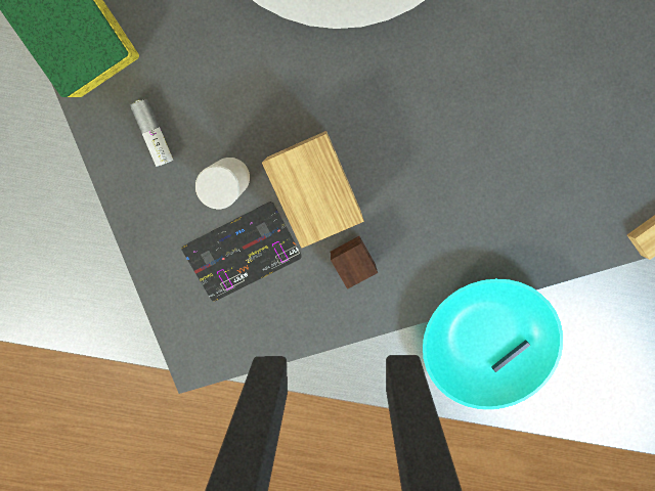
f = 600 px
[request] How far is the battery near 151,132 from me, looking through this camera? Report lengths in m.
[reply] The camera is 0.456 m from the battery near 151,132.
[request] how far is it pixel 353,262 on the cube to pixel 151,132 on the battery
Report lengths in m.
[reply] My estimate is 0.184 m.
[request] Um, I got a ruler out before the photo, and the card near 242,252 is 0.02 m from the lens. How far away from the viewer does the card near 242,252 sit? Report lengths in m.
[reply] That 0.02 m doesn't fit this picture. I'd estimate 0.492 m.
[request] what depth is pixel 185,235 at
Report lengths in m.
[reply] Roughly 0.49 m.
